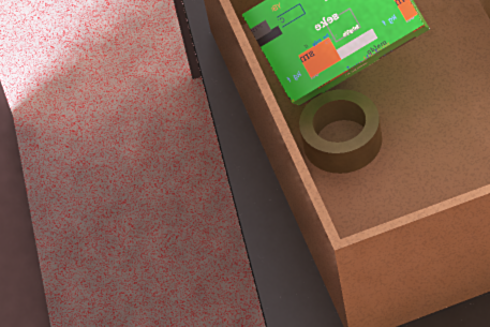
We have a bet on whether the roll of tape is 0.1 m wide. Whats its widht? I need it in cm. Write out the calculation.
Distance ≈ 311.7 cm
Opposite edges: (302, 137), (380, 125)
Size in pixels = √((380 - 302)² + (137 - 125)²) = 79 px
Focal length ≈ 2210 px
Real size = distance · size in pixels / focal length = 311.7 · 79 / 2210 = 11.1 cm
